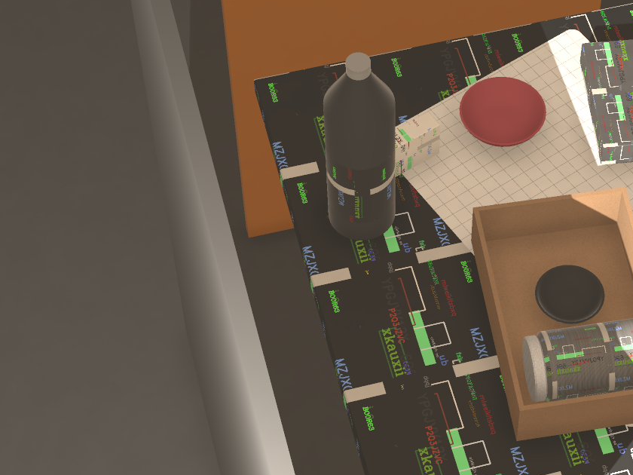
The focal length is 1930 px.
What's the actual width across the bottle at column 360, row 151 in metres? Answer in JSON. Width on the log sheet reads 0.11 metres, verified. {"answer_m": 0.11}
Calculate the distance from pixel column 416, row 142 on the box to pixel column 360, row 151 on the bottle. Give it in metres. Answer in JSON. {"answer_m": 0.25}
